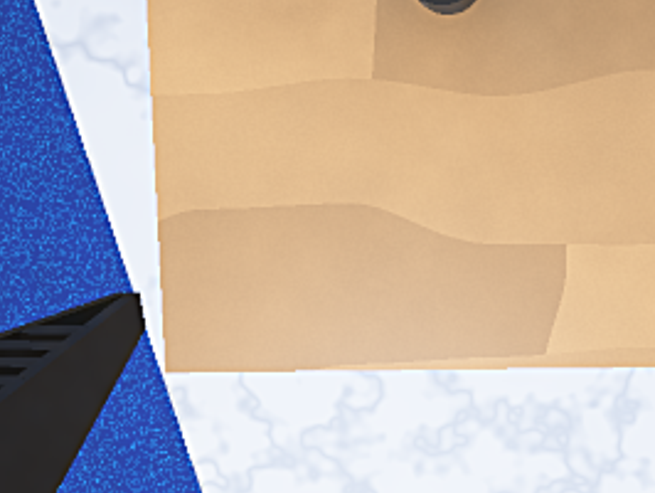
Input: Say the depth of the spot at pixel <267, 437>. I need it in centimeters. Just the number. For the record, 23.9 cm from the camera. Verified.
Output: 23.9
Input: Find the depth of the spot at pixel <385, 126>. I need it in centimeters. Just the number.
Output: 21.8
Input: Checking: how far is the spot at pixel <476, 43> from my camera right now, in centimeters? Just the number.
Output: 21
